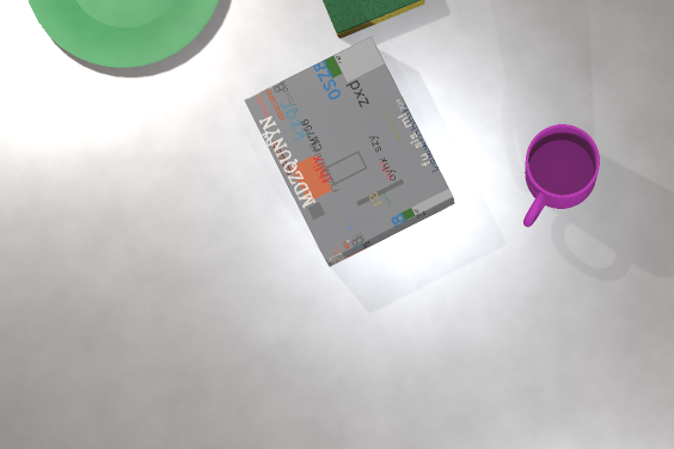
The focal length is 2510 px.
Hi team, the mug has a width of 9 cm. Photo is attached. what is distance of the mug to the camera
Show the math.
Physical span ≈ 9.0 cm (given)
Endpoints: (525, 175), (596, 176)
Span in the image = √((596 − 525)² + (176 − 175)²) = 71 px
Distance = focal length × physical span / span in the image = 2510 × 9.0 / 71 = 318.2 cm
